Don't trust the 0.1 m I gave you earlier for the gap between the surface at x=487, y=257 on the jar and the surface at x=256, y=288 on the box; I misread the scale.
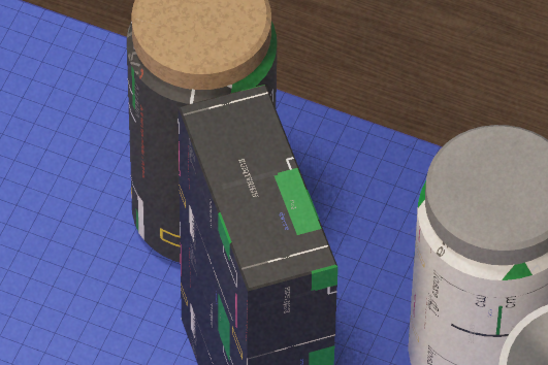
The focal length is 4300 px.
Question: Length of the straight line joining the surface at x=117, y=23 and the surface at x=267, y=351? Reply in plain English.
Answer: A straight line from the surface at x=117, y=23 to the surface at x=267, y=351 would be 1.07 m long.

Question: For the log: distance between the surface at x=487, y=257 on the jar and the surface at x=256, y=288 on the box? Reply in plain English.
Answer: The segment joining the surface at x=487, y=257 on the jar and the surface at x=256, y=288 on the box has a length of 0.11 m.

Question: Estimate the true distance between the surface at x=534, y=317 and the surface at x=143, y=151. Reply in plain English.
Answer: In the real scene, the surface at x=534, y=317 and the surface at x=143, y=151 are separated by 0.19 m, point to point.

